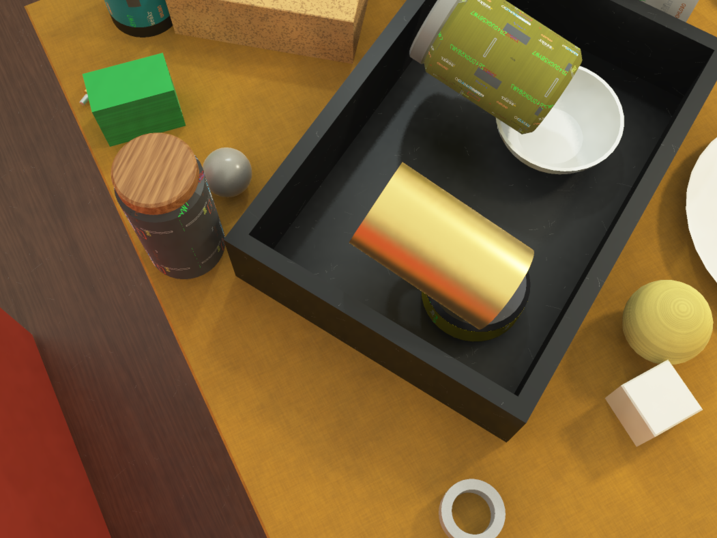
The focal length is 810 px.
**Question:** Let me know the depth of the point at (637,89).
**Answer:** Roughly 0.76 metres.

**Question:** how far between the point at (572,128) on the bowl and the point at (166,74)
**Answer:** Around 0.363 metres.

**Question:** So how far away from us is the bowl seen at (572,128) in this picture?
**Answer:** About 0.738 metres.

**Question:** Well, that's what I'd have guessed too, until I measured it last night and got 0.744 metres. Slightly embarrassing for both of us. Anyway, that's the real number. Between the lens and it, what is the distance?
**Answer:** The camera is 0.744 metres from the bowl seen at (572,128).

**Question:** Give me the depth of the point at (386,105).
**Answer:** 0.756 metres.

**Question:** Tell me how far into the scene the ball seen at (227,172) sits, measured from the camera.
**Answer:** The camera is 0.684 metres from the ball seen at (227,172).

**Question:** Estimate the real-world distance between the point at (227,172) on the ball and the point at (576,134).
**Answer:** It comes to 0.317 metres.

